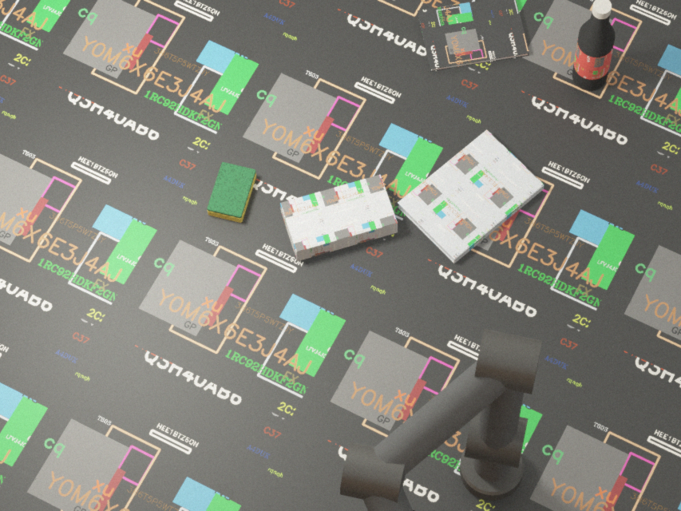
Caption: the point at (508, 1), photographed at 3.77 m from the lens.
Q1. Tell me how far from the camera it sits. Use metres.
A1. 3.77 m

